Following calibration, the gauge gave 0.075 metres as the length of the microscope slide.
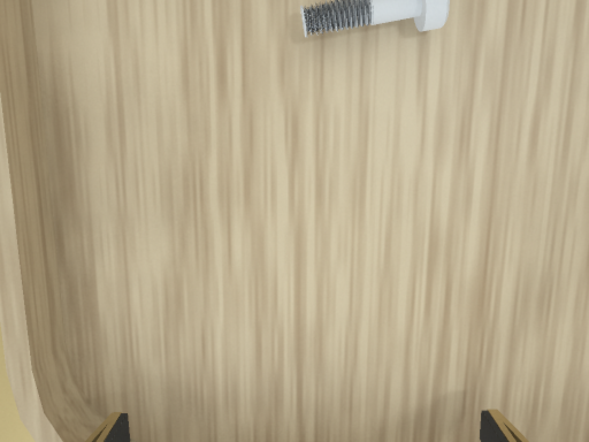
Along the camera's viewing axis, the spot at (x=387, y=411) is 0.153 metres out.
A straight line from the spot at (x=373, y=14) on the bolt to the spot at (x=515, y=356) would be 0.107 metres long.
